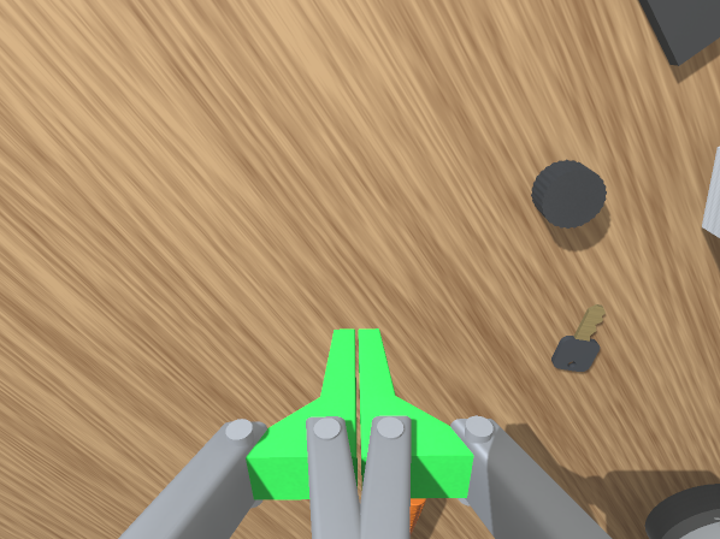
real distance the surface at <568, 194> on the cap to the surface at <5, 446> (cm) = 34.4
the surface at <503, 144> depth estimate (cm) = 18.5
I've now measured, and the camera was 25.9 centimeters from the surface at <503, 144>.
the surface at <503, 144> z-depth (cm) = 25.9
